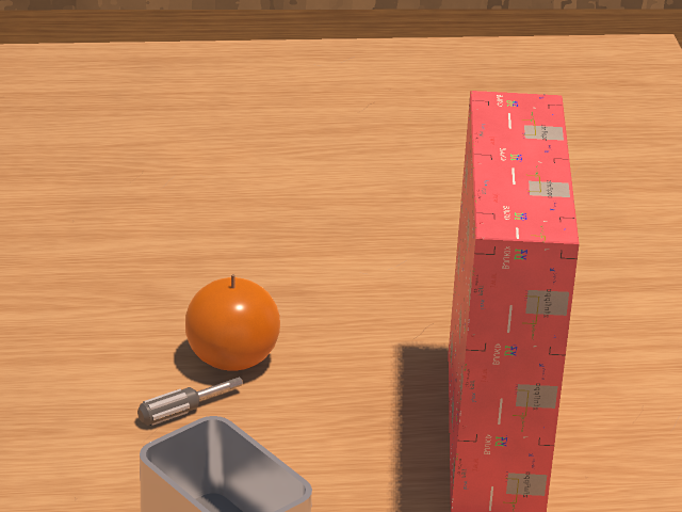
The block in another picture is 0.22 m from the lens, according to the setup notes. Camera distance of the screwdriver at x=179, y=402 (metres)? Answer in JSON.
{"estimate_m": 1.37}
